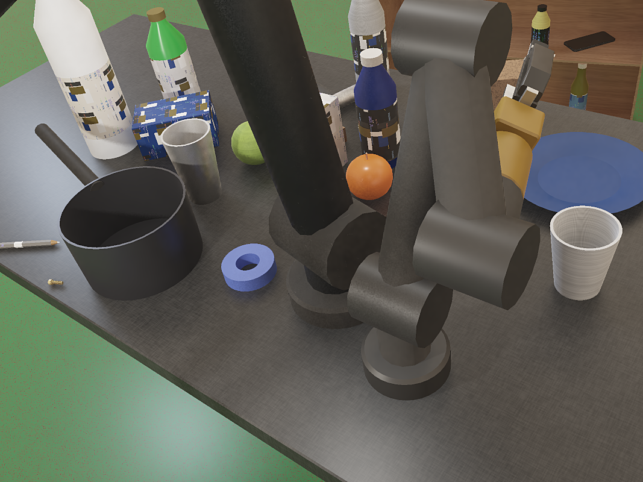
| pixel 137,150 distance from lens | 115 centimeters. |
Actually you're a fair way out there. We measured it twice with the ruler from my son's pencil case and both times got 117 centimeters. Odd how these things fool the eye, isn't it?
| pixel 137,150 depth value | 117 centimeters. |
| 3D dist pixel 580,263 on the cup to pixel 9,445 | 165.6 centimeters. |
